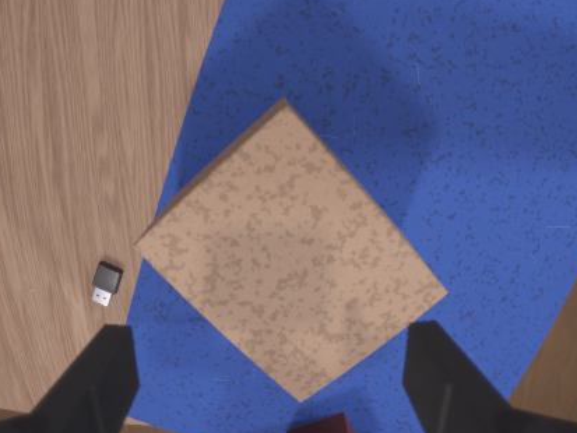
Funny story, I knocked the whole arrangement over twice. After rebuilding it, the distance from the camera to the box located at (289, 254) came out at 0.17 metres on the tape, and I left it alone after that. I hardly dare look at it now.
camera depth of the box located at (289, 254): 0.17 metres
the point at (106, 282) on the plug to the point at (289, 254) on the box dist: 0.14 metres
